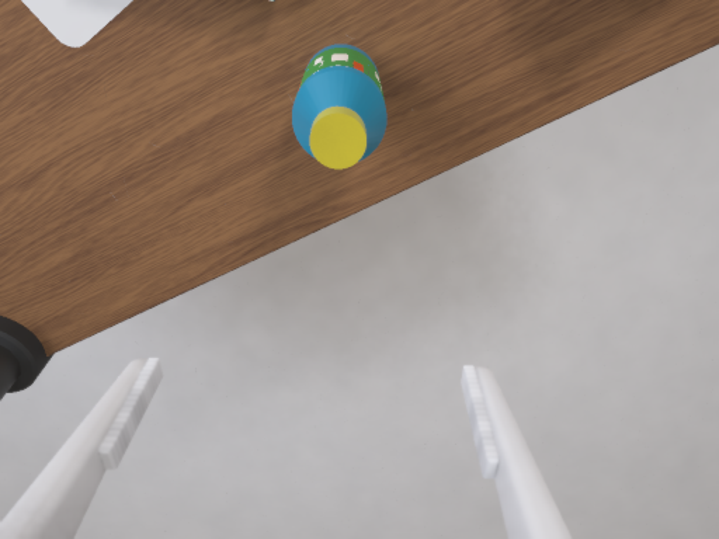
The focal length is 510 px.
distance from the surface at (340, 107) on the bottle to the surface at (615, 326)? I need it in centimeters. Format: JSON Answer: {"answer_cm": 132.6}
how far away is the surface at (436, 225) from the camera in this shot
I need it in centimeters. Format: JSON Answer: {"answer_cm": 119.1}
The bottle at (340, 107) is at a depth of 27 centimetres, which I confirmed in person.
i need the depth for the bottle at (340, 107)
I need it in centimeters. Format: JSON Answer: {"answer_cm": 27}
